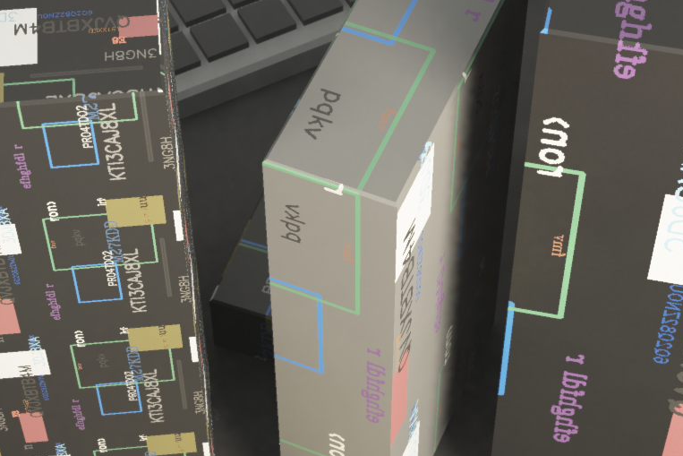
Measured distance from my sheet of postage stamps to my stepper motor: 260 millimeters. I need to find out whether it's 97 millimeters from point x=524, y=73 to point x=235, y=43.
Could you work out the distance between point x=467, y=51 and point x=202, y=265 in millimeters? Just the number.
203

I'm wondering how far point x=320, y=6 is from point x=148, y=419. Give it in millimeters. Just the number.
219

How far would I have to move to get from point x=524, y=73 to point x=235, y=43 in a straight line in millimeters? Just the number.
105

